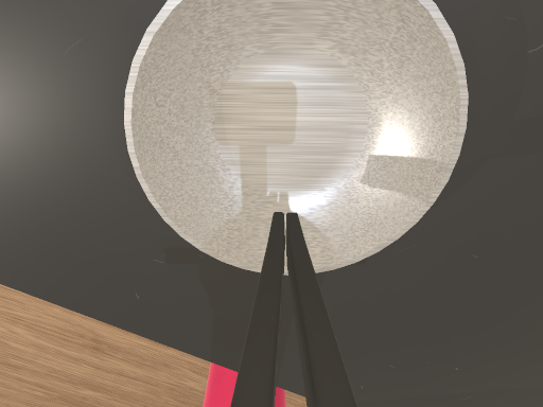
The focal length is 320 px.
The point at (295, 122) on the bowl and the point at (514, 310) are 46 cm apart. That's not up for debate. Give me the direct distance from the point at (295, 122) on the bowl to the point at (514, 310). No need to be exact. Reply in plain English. Using the given value, 46 cm.
